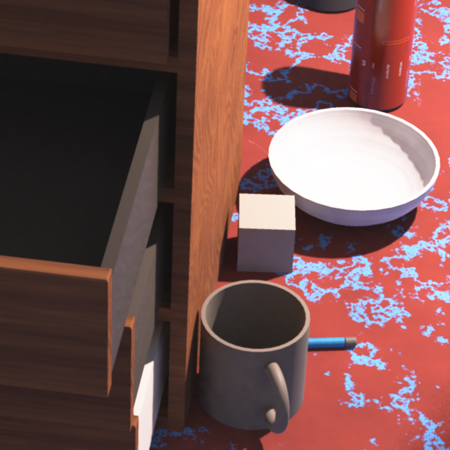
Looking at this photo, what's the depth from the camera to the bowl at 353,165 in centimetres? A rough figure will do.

175

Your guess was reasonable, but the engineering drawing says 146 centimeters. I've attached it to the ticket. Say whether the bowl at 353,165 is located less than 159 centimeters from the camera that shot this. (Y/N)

Y

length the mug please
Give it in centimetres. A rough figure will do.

9

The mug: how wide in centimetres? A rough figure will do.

6

